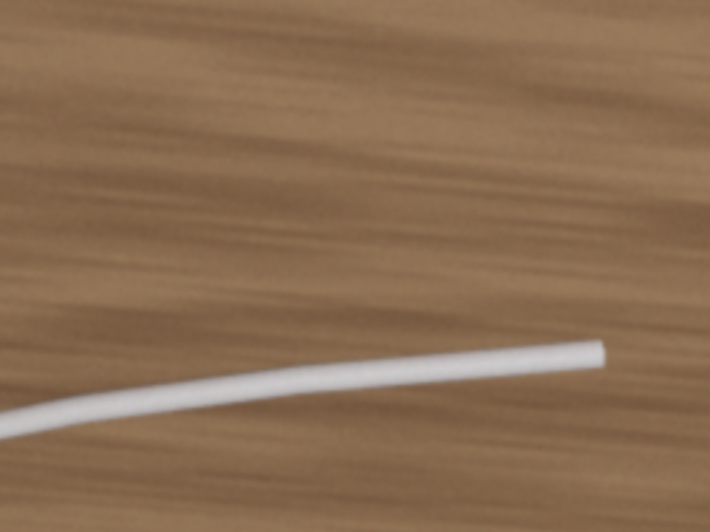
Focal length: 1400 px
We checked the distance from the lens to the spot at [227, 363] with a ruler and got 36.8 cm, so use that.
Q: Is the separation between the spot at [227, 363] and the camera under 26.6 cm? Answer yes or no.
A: no
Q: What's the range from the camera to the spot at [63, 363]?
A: That's 36.6 cm.
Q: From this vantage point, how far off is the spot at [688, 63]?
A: Depth: 34 cm.
